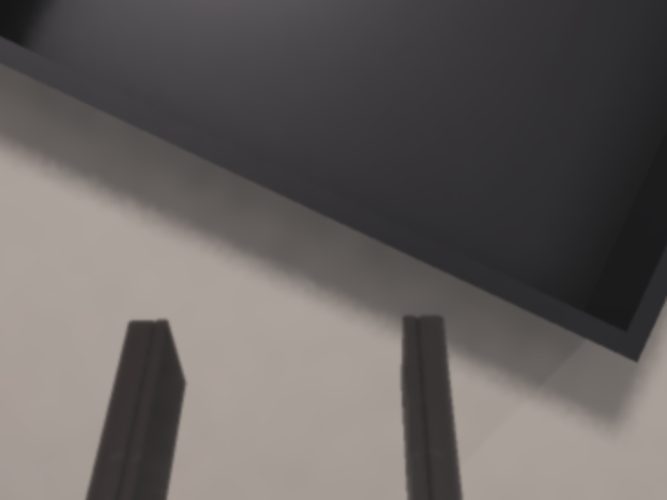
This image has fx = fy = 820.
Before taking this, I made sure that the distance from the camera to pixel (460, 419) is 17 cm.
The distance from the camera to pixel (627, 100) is 16.5 cm.
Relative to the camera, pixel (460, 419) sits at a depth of 17 cm.
